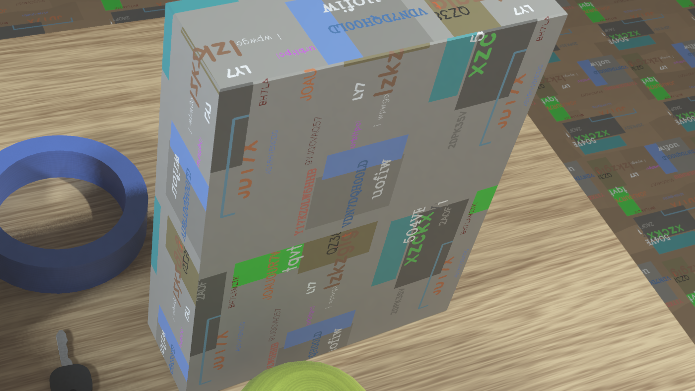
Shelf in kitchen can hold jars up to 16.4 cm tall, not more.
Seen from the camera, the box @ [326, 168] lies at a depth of 47.2 cm.
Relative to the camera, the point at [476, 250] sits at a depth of 67.7 cm.
